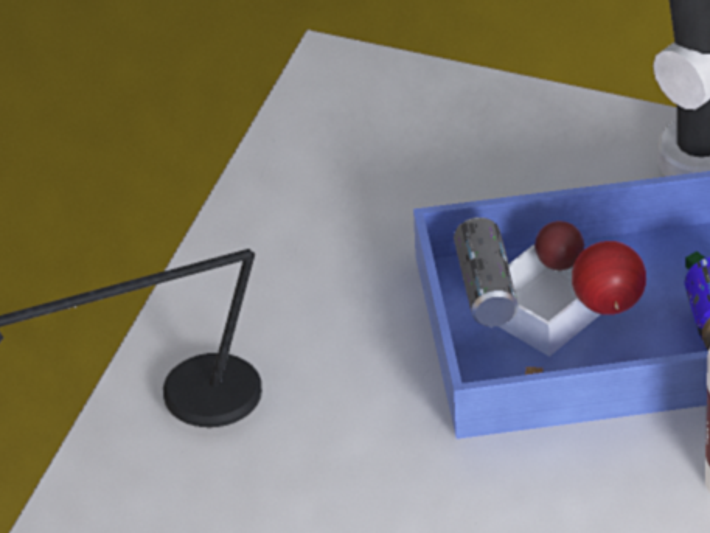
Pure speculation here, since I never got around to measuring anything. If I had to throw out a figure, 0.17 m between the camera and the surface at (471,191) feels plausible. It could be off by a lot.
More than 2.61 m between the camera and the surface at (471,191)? yes
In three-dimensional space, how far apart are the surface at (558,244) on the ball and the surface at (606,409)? 0.21 m
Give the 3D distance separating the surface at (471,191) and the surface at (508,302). 0.3 m
